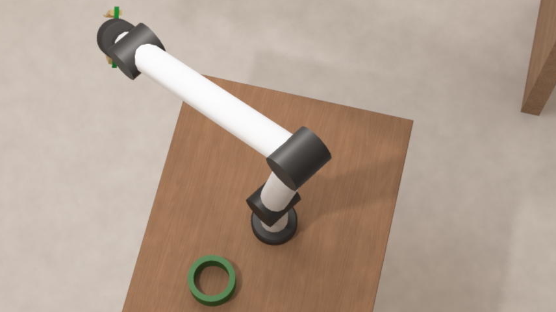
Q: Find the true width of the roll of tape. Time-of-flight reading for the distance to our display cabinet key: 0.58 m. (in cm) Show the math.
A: Depth ≈ 248.8 cm
Edges: (188, 285), (235, 276)
Span in pixels = √((235 − 188)² + (285 − 276)²) = 48 px
Focal length ≈ 1180 px
True span = depth × span in pixels / focal length = 248.8 × 48 / 1180 = 10.1 cm
